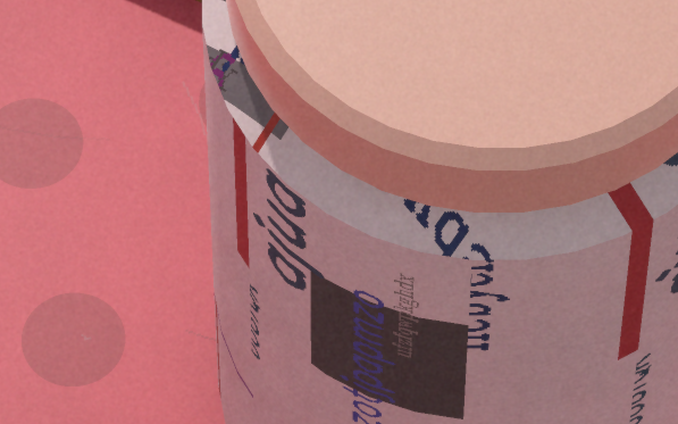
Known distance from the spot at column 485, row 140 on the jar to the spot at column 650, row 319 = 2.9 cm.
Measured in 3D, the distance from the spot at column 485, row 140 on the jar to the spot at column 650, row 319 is 2.9 cm.
